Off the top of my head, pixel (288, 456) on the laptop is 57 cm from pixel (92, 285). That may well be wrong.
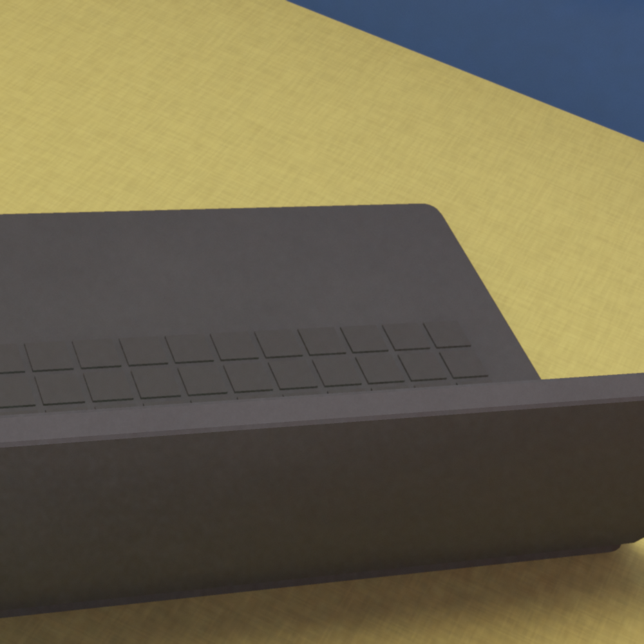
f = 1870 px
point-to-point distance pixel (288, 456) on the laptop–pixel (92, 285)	28 cm
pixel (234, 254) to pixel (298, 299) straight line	4 cm
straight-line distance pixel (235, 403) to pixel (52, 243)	33 cm
